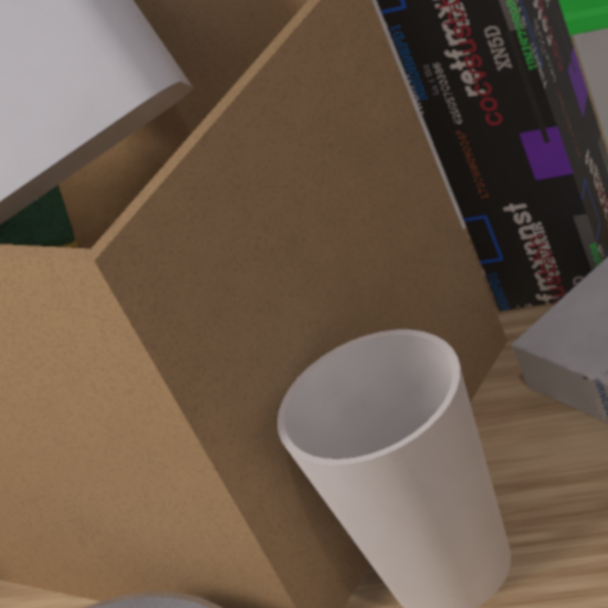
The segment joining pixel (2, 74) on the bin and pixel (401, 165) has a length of 18 centimetres.
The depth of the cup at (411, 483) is 63.5 centimetres.
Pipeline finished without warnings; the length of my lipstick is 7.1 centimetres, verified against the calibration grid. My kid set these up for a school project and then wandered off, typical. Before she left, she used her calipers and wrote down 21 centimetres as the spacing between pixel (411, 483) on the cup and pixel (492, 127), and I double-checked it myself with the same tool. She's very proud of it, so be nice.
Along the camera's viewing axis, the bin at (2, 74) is 67.5 centimetres out.
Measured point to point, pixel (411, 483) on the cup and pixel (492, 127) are 21 centimetres apart.
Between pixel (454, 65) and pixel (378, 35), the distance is 5.1 centimetres.
